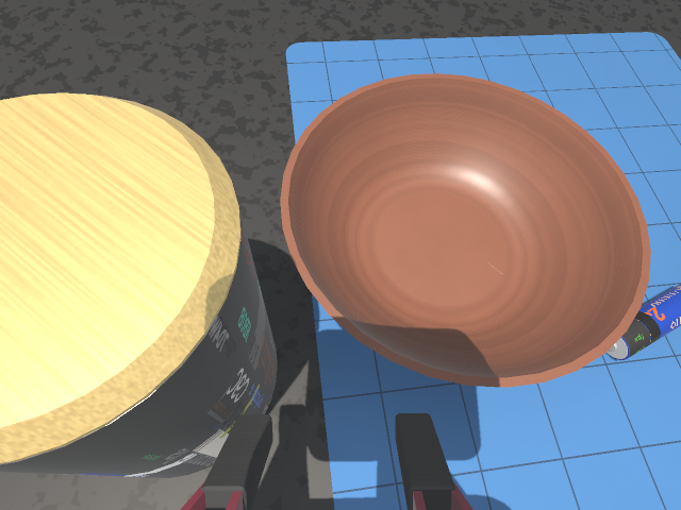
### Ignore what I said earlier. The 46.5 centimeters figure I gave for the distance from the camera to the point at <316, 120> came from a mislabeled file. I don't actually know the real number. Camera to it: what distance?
Close to 18.3 centimeters.

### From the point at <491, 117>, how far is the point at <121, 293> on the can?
Roughly 18.8 centimeters in a straight line.

